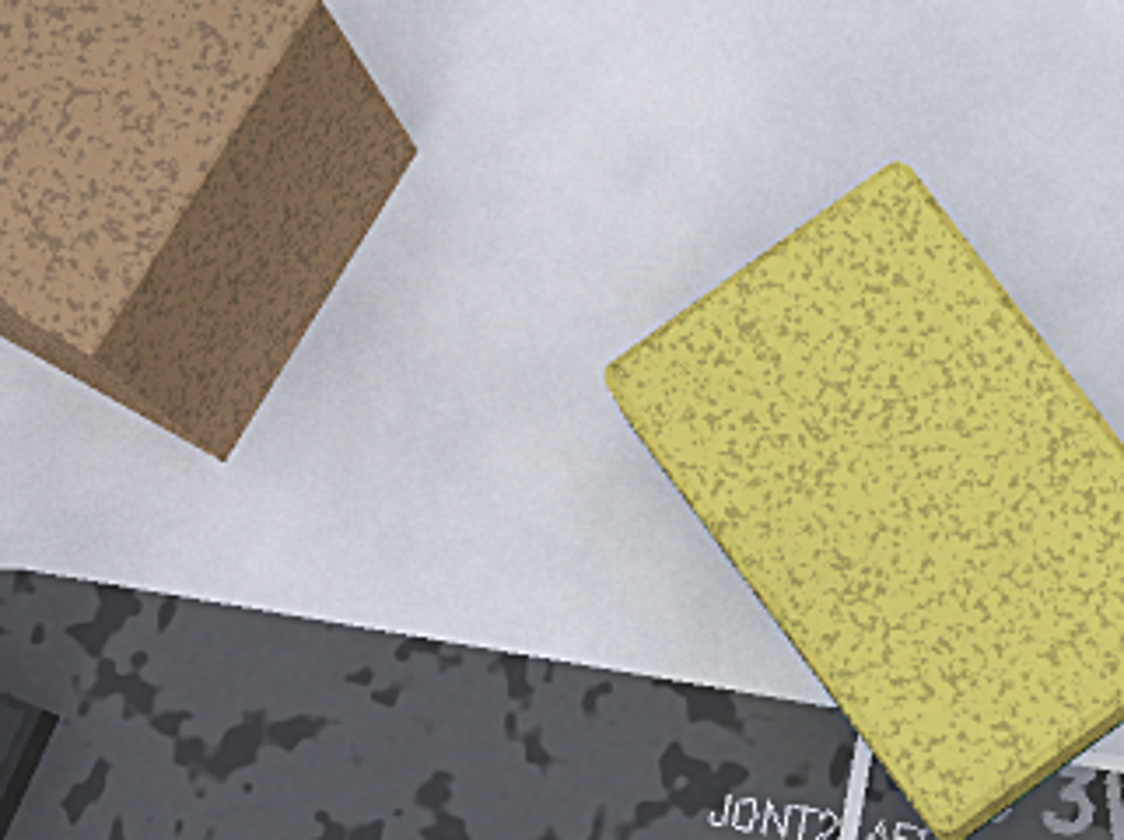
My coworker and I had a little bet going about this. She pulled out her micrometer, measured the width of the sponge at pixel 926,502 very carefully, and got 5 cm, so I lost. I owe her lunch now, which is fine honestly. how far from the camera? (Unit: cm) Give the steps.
True span = 5.0 cm (your figure)
Edge pixels: (772, 612), (1076, 387)
Span in pixels = √((1076 − 772)² + (612 − 387)²) = 378 px
Focal length ≈ 3270 px
Distance = focal length × true span ÷ span in pixels = 3270 × 5.0 ÷ 378 = 43.3 cm
